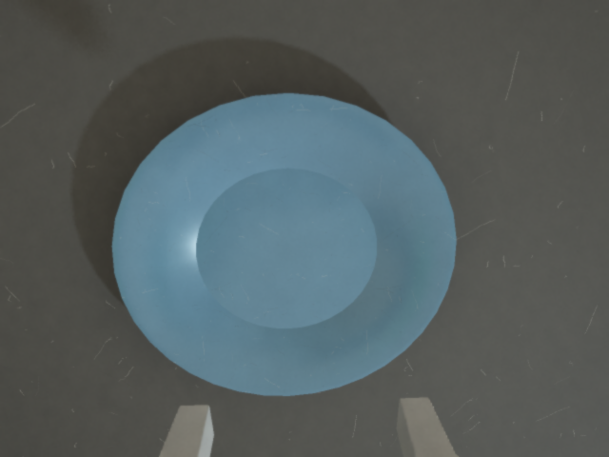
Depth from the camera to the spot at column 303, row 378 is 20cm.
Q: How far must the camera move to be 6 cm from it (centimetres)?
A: 14 cm
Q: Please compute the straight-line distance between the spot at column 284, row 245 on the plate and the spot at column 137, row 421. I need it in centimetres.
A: 12.5 cm
